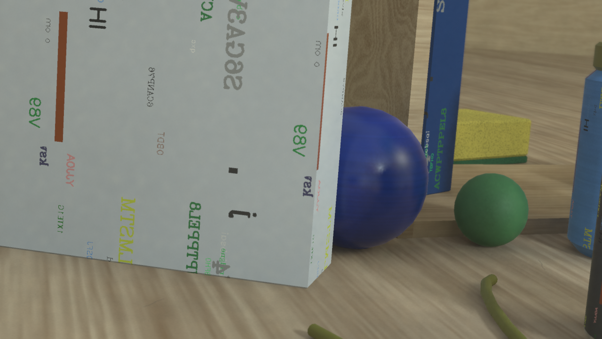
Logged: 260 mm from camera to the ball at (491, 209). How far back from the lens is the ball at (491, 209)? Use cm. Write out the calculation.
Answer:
Distance ≈ 26.0 cm (as stated)
There's nothing to calculate: the depth is 26.0 cm.
